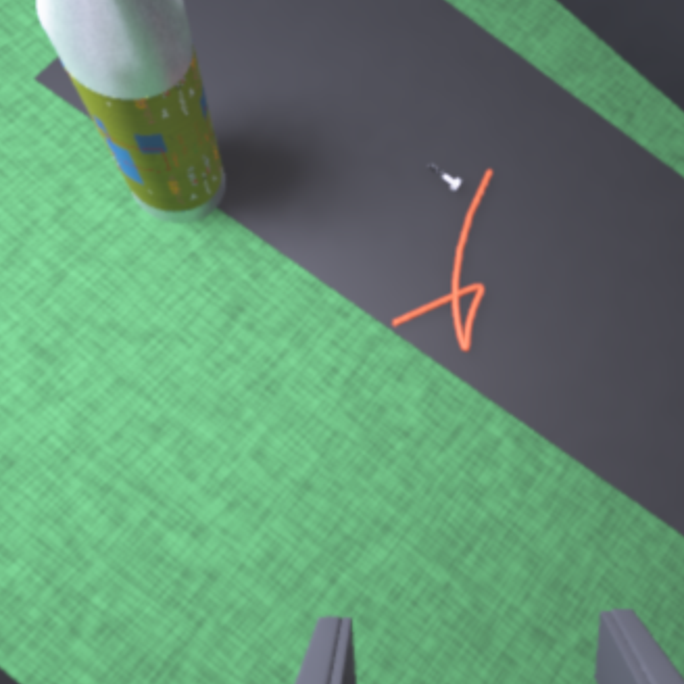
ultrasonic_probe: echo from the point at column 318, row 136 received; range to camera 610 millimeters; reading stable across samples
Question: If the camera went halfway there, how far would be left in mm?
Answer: 305 millimeters

